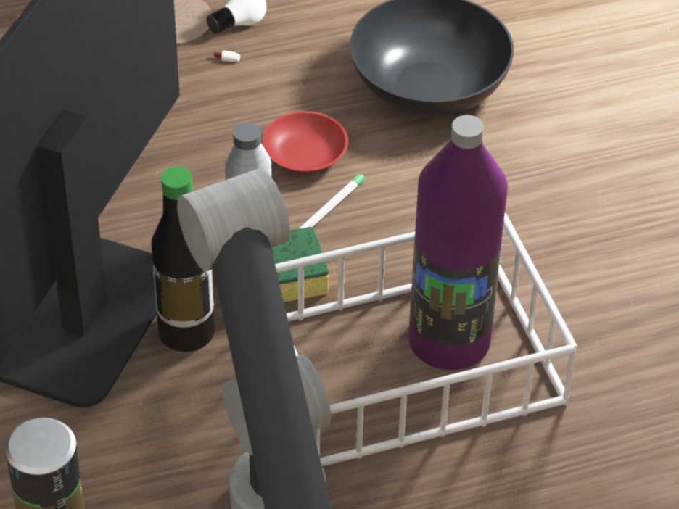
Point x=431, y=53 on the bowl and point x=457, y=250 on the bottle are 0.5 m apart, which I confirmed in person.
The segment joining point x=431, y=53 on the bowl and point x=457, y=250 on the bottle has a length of 0.5 m.
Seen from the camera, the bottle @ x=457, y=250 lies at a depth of 1.8 m.
